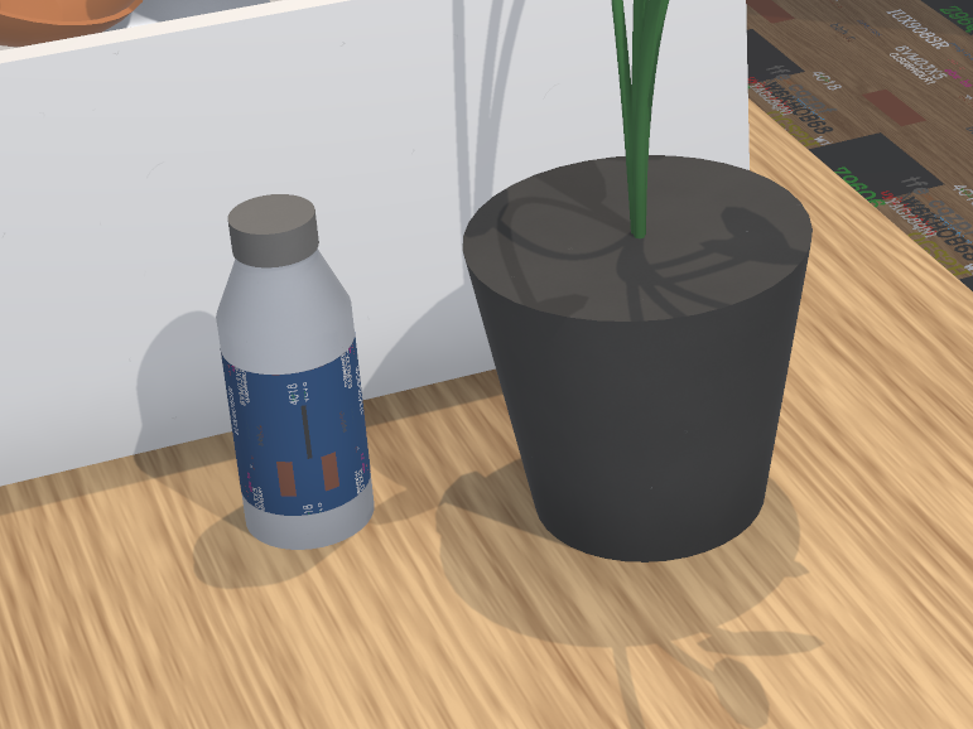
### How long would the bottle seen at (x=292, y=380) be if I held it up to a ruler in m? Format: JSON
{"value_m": 0.13}

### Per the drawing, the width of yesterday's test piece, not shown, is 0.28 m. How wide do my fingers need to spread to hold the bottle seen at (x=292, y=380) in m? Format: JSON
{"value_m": 0.05}

